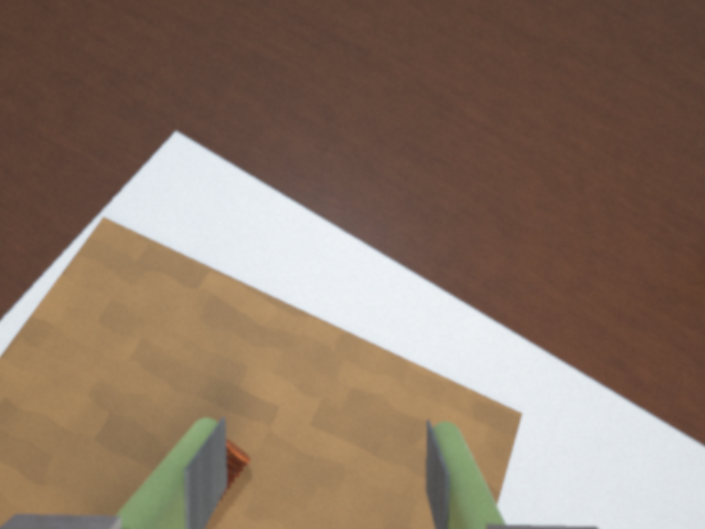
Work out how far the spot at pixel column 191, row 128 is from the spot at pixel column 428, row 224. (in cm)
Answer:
74.6
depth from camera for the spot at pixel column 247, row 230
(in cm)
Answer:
29
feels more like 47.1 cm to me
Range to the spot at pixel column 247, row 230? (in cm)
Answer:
29
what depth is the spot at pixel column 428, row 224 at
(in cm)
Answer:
126
